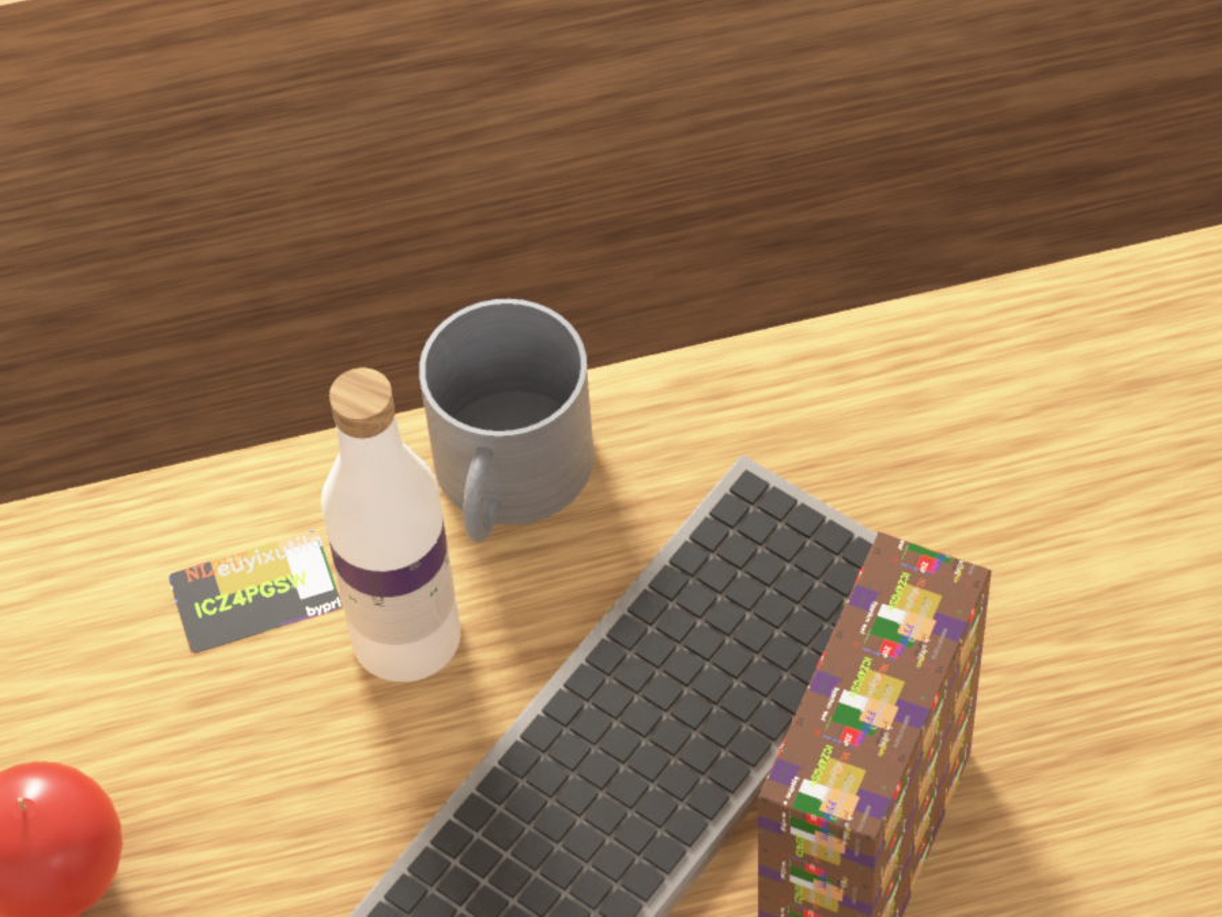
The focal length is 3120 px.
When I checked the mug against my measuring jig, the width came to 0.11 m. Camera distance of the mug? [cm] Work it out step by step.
True size: about 11.0 cm, as given
Opposite edges: (429, 430), (589, 404)
Apparent size = sqrt((589 - 429)^2 + (430 - 404)^2) = 162 px
Distance = focal length * true size / apparent size = 3120 * 11.0 / 162 = 211.9 cm
